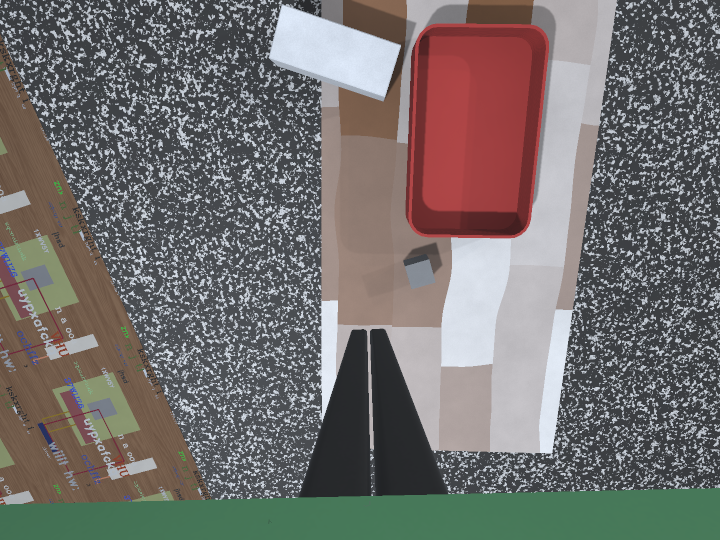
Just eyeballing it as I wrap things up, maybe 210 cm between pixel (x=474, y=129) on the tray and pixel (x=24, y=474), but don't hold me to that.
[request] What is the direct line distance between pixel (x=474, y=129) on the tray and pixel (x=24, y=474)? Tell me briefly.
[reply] Pixel (x=474, y=129) on the tray and pixel (x=24, y=474) are 153.3 cm apart.
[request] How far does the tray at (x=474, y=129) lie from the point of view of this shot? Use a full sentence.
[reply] In camera coordinates, the tray at (x=474, y=129) has a depth of 39.3 cm.
